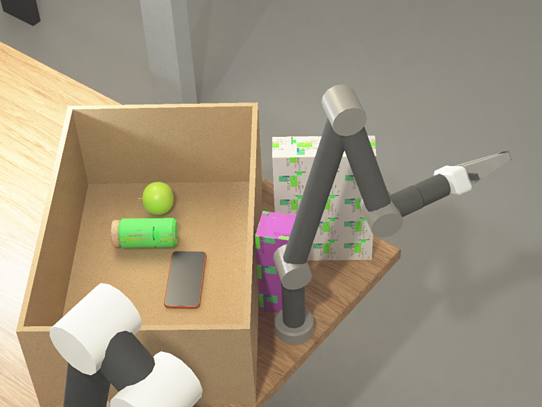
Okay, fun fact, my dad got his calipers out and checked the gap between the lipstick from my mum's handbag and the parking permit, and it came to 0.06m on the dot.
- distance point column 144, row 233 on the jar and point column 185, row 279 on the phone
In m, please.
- 0.13m.
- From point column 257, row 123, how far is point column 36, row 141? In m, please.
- 0.61m.
